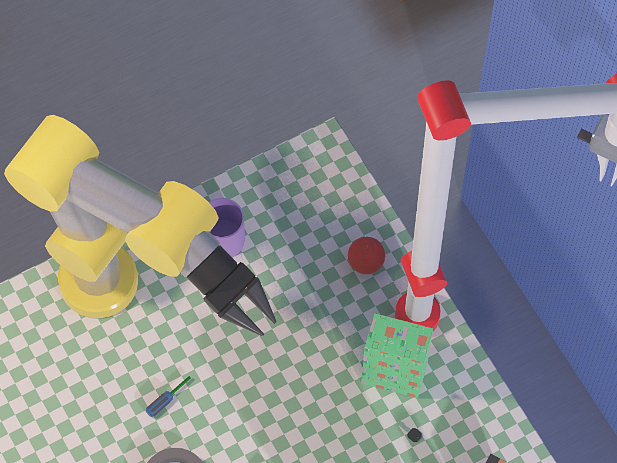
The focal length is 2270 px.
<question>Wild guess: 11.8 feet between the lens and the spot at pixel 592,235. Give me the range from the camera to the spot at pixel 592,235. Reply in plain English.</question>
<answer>I'd estimate 13.7 feet.</answer>
